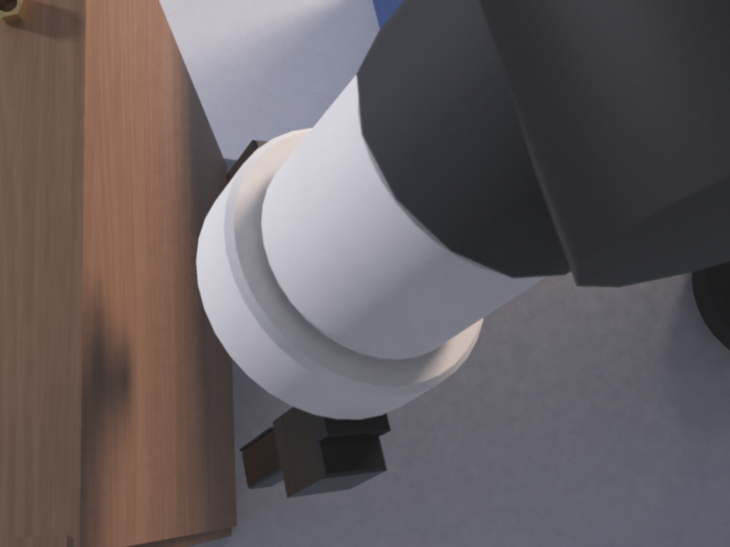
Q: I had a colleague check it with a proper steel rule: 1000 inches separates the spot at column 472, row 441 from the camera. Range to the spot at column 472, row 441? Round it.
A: That 1000 inches doesn't fit this picture. I'd estimate 24 inches.
